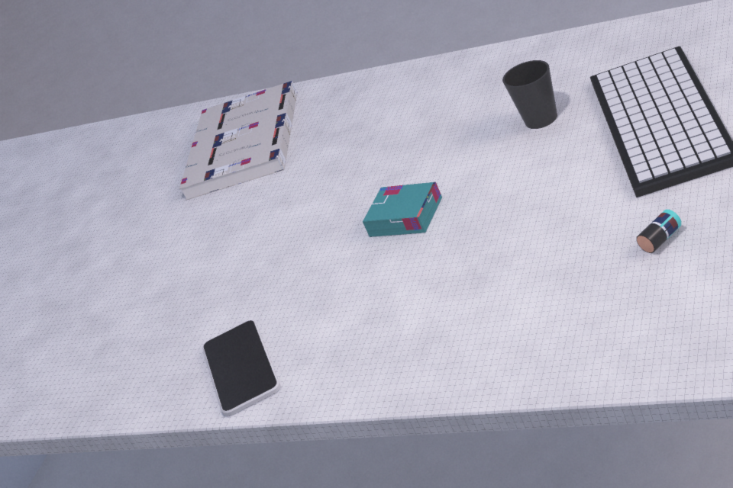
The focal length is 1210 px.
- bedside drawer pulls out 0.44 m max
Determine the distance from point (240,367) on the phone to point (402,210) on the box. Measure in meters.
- About 0.3 m
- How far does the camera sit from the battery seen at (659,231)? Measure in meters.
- About 1.37 m
